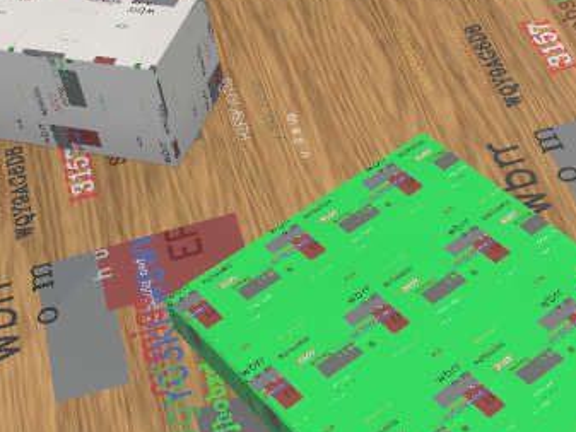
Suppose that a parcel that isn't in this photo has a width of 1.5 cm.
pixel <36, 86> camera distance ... 75 cm.
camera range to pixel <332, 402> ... 61 cm.
